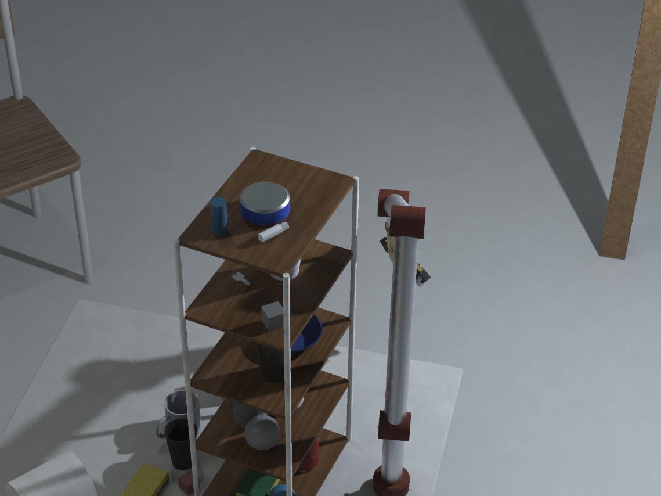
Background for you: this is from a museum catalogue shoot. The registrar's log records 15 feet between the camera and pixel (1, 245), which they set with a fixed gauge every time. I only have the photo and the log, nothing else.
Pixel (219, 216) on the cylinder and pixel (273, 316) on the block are 0.7 feet apart.
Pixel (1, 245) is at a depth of 15 feet.
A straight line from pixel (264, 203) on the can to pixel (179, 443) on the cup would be 2.3 feet long.
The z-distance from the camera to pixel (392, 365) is 8.9 feet.
